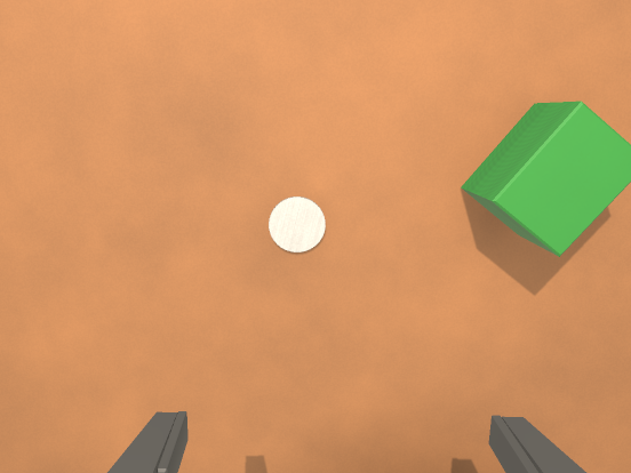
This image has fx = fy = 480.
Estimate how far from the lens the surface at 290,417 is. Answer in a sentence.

The surface at 290,417 sits 23 cm from the camera.

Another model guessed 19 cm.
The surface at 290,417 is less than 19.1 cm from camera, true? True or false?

False

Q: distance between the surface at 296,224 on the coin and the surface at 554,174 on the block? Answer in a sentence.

Between the surface at 296,224 on the coin and the surface at 554,174 on the block, the distance is 9.8 cm.

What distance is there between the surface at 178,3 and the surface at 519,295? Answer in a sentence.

The segment joining the surface at 178,3 and the surface at 519,295 has a length of 18.8 cm.

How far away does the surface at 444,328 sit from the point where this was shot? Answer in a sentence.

The camera sees the surface at 444,328 at a depth of 22.2 cm.

